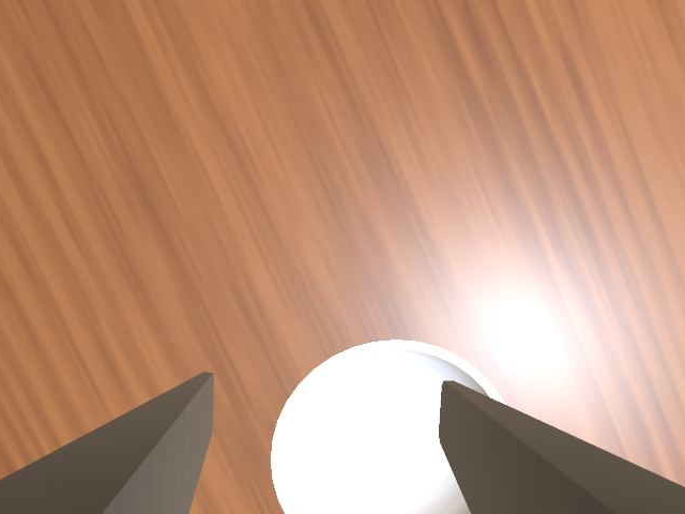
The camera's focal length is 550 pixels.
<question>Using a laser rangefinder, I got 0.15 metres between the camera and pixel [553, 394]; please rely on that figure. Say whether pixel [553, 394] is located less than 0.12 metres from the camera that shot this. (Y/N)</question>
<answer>N</answer>
